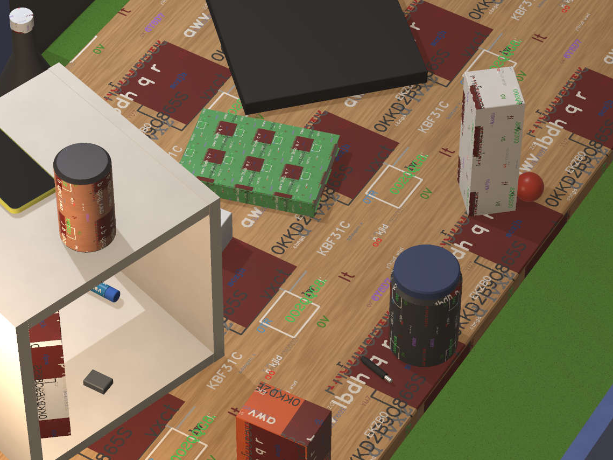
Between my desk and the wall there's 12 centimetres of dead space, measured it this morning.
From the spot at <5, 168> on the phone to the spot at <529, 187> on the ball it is 74 centimetres.
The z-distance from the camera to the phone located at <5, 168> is 316 centimetres.
